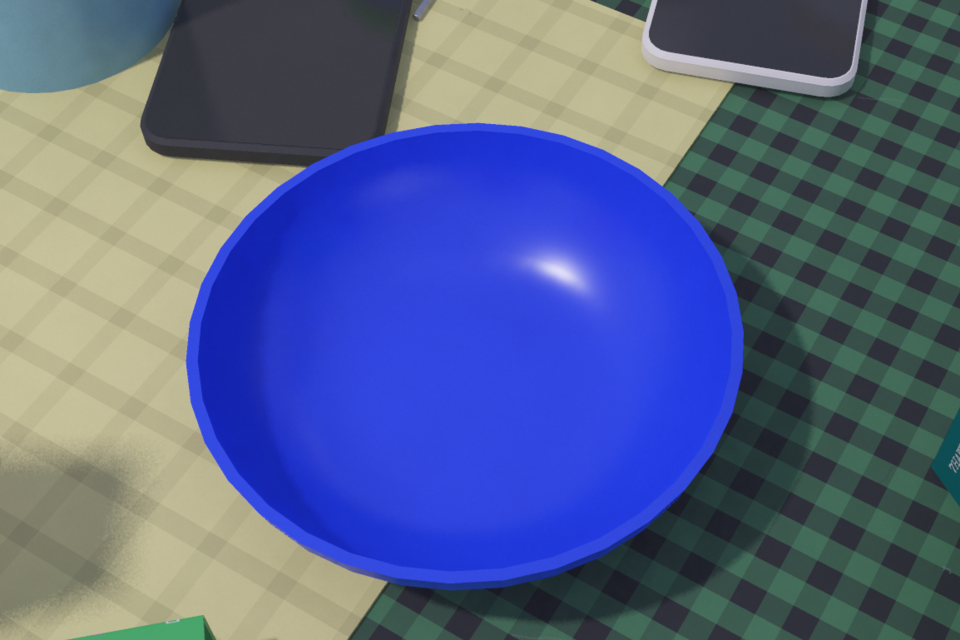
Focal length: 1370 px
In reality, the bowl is 5.6 inches wide.
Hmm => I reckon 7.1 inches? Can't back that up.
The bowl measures 5.6 inches across.
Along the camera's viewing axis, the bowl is 15.3 inches out.
